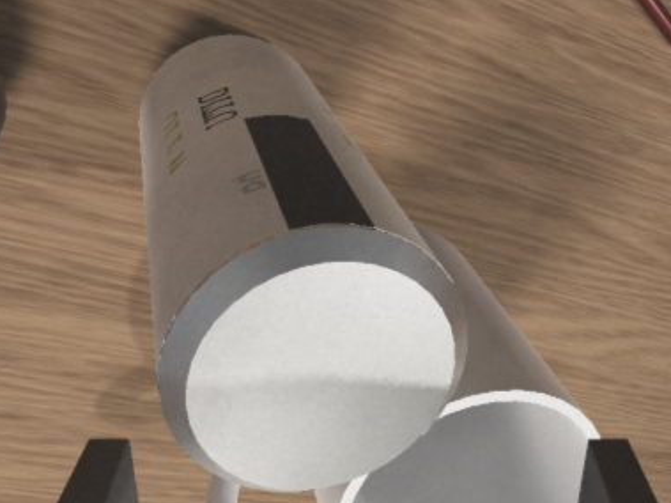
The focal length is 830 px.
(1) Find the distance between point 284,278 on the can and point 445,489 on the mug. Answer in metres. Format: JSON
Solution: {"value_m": 0.171}
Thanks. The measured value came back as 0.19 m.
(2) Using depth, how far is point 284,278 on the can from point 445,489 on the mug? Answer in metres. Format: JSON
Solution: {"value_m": 0.19}
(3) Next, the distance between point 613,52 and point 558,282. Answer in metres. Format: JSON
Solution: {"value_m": 0.1}
